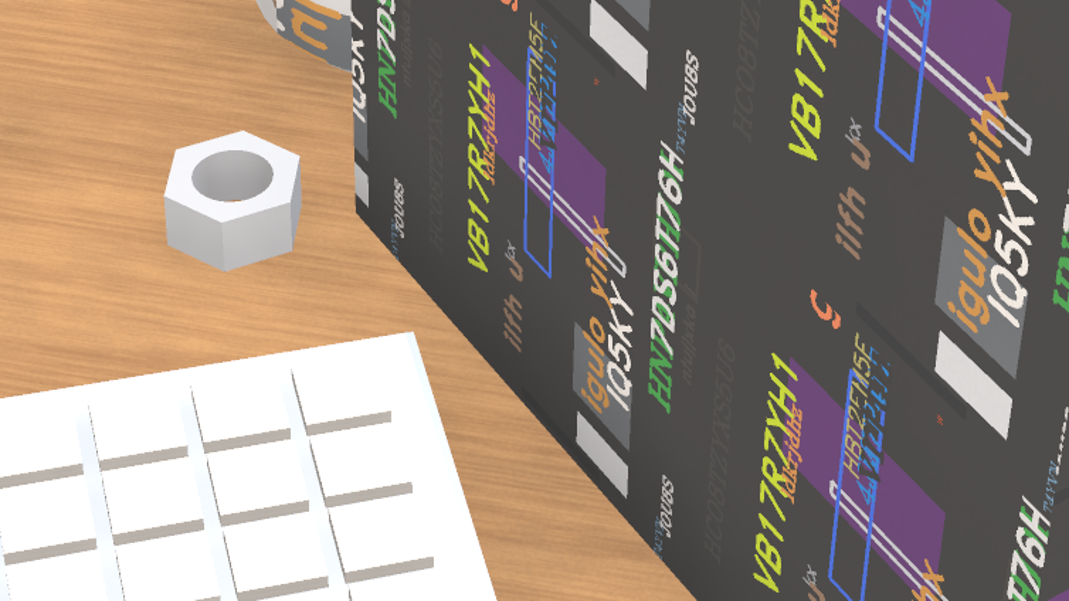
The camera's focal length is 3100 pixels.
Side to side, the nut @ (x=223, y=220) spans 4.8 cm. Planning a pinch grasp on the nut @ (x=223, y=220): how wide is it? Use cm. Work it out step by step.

Actual size = 4.8 cm (as stated)
There's nothing to calculate: the width is 4.8 cm.
